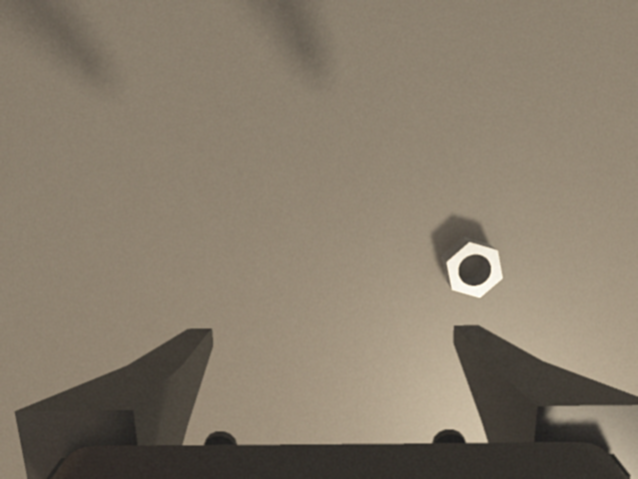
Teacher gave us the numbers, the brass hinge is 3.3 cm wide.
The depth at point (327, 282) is 21.8 cm.
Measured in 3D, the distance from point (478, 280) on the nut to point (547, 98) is 7.2 cm.
